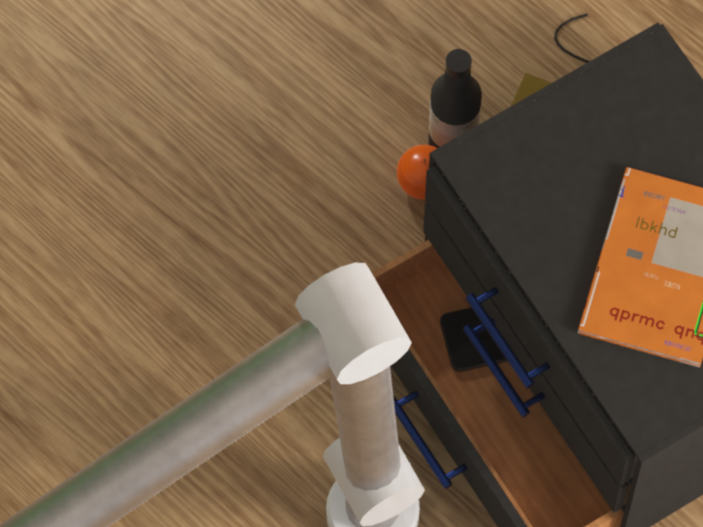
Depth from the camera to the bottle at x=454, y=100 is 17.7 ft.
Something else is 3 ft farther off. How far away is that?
20.7 ft.
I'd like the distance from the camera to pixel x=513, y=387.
Around 17.8 ft.
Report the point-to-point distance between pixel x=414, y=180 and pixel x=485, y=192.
Around 1.3 ft.
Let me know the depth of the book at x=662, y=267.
Around 16.6 ft.
